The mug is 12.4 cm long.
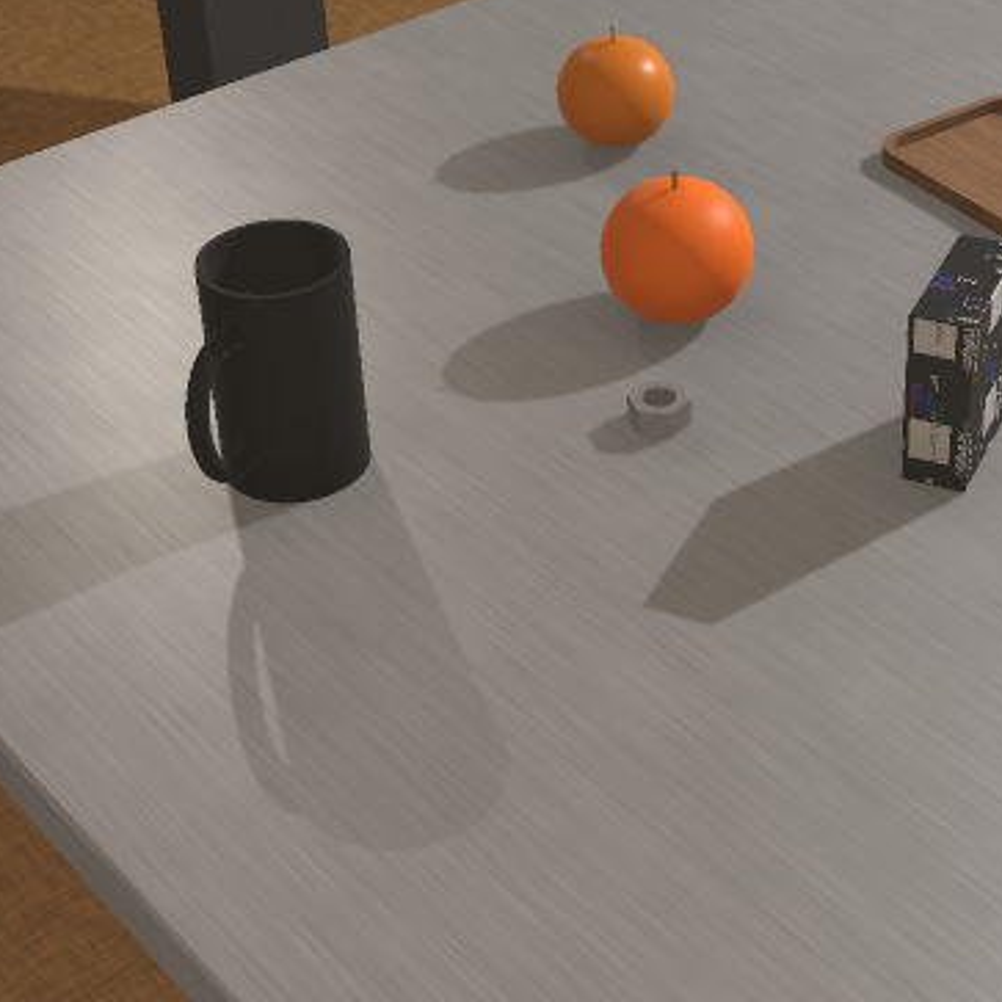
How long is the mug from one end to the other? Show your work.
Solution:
True size ≈ 12.4 cm (as stated)
Answer: 12.4 cm
